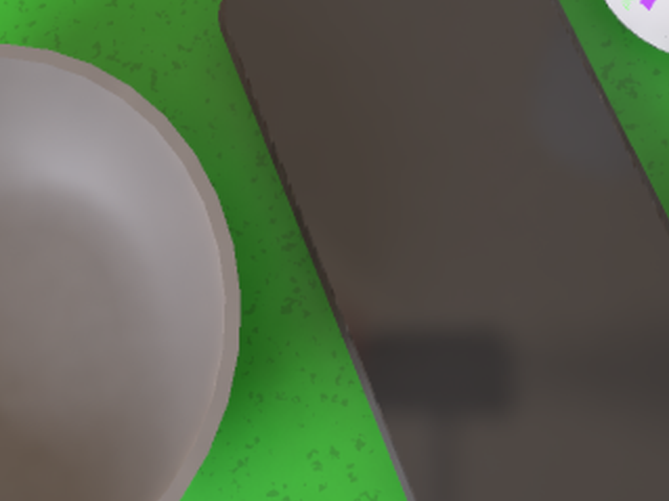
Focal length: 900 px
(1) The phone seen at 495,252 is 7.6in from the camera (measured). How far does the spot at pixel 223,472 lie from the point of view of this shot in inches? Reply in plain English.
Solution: It's 7.9in away.
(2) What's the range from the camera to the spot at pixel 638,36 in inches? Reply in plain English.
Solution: The camera is 7.9in from the spot at pixel 638,36.
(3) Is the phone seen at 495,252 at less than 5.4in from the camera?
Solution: No
